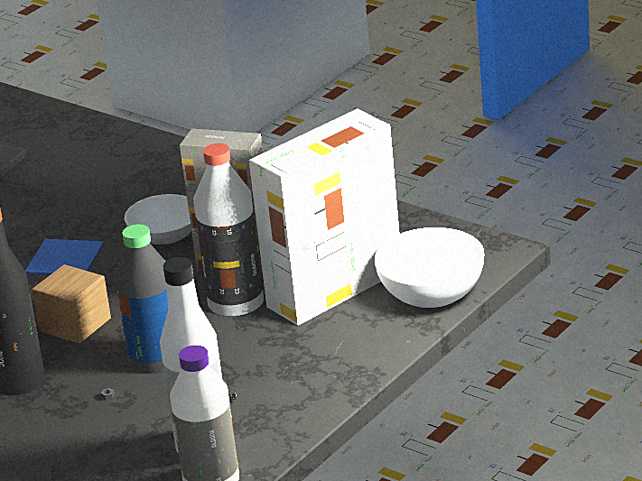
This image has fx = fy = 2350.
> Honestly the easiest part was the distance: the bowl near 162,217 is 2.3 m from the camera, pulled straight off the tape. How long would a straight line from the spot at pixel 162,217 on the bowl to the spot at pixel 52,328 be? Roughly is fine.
0.2 m
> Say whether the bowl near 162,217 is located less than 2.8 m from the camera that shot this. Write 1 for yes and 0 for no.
1
